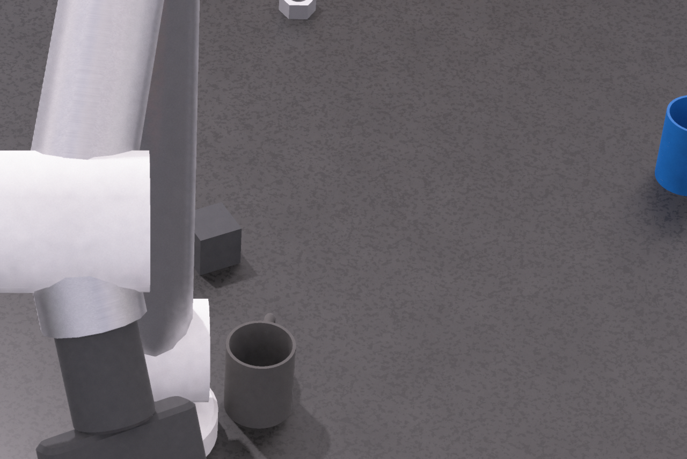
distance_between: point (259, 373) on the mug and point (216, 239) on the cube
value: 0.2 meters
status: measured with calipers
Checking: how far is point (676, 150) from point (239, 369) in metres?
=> ~0.5 meters
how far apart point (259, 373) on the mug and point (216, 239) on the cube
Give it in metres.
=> 0.2 meters
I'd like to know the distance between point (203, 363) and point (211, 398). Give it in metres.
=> ~0.1 meters
